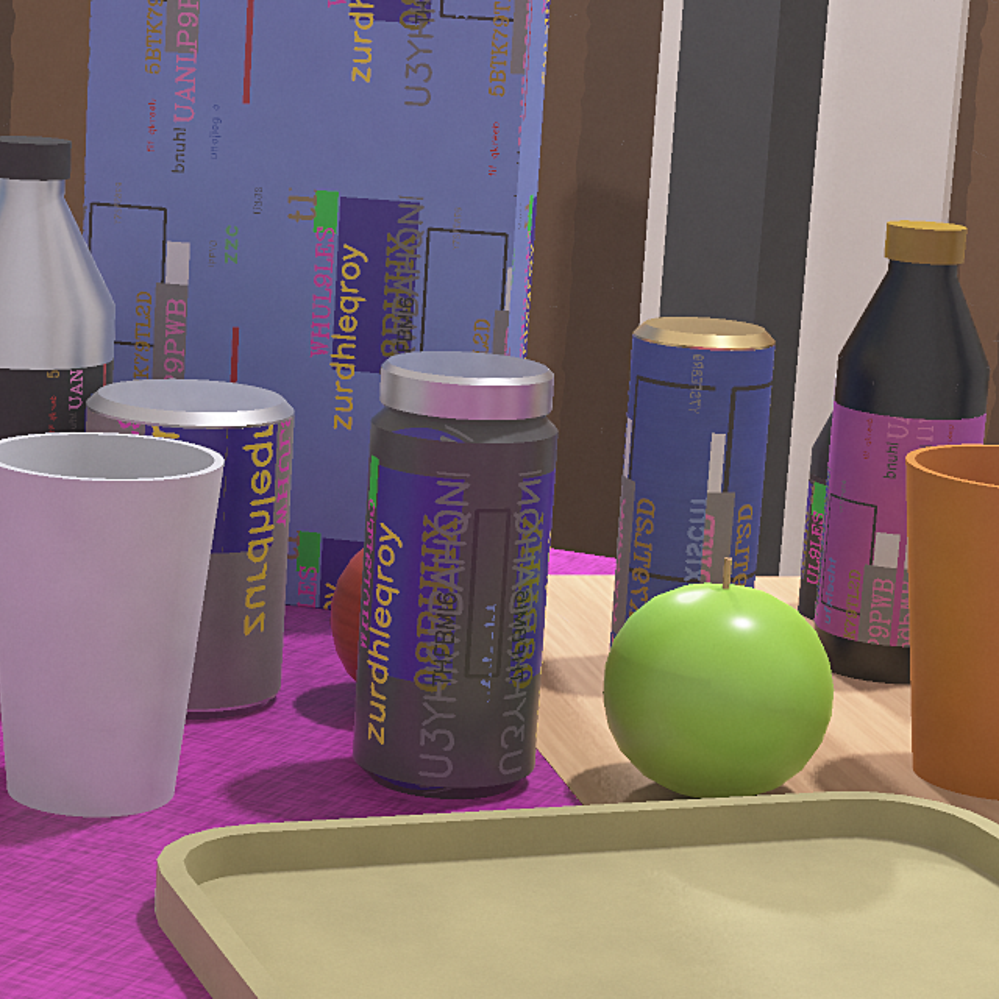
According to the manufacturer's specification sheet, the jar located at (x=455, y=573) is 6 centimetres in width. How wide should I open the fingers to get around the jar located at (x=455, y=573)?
6 centimetres
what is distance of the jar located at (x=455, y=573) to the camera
~91 centimetres
